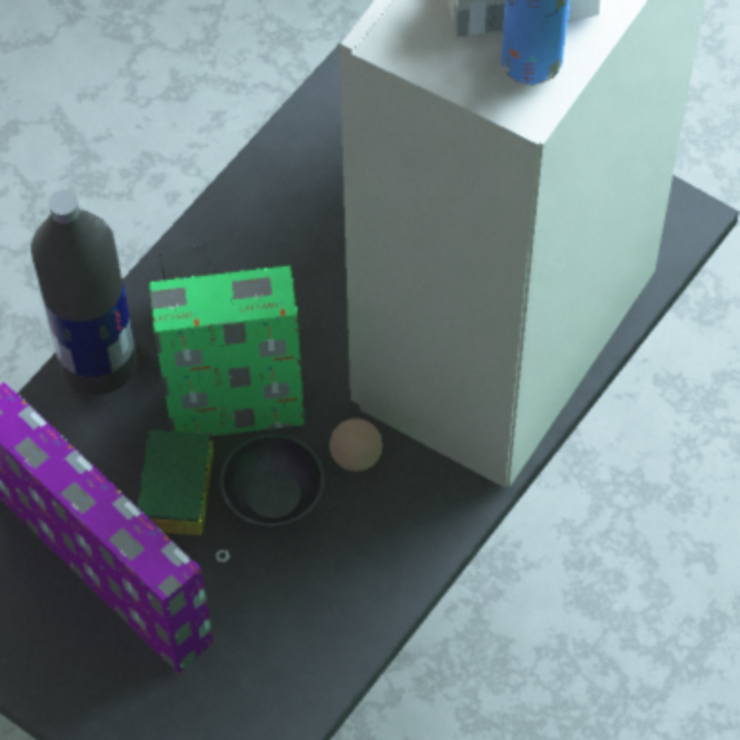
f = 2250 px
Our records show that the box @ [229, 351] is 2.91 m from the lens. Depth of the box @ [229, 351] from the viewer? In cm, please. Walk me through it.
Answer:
Distance from the camera ≈ 291.0 cm (as stated)
No estimate is needed, so the answer is 291.0 cm.
